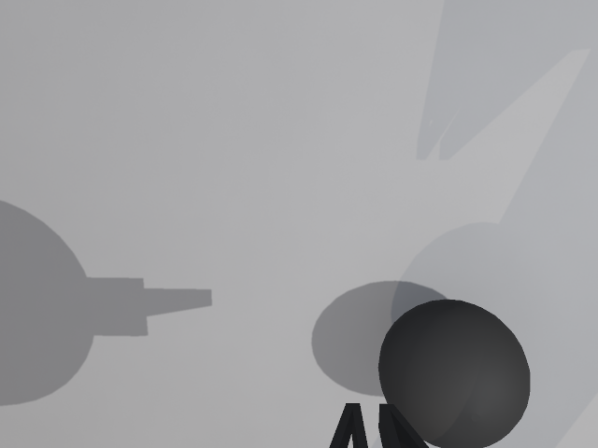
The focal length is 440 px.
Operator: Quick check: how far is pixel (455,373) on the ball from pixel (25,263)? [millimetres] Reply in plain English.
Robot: Going straight from pixel (455,373) on the ball to pixel (25,263) covers 190 mm.
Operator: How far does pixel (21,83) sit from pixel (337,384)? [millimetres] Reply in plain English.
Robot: The Euclidean distance from pixel (337,384) to pixel (21,83) measures 193 mm.
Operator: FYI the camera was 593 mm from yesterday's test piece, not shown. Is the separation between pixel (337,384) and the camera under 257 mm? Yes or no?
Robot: yes
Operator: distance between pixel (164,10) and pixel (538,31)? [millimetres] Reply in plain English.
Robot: Taking depth into account, pixel (164,10) and pixel (538,31) are 148 mm apart.
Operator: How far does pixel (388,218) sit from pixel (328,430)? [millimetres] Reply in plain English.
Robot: Measured point to point, pixel (328,430) and pixel (388,218) are 110 mm apart.
